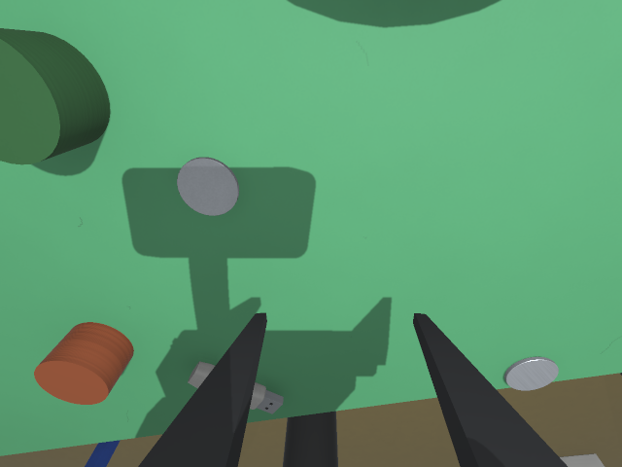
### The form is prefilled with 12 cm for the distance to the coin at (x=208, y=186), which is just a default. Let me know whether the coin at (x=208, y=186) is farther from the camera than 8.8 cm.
yes

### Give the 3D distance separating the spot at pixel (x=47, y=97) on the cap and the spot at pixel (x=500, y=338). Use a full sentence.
A string stretched from the spot at pixel (x=47, y=97) on the cap to the spot at pixel (x=500, y=338) would measure 19.5 cm.

